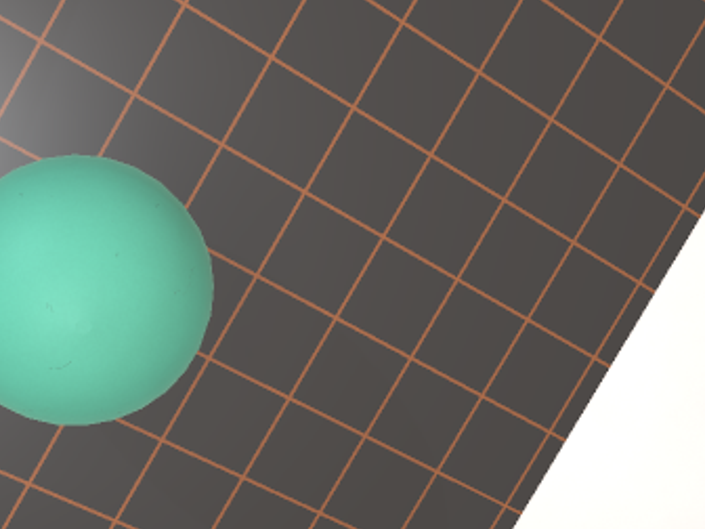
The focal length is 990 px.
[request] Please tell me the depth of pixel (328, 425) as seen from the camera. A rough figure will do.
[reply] The z-distance from the camera to pixel (328, 425) is 30 cm.
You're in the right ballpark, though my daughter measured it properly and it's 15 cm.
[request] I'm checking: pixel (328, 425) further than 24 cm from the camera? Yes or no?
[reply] no
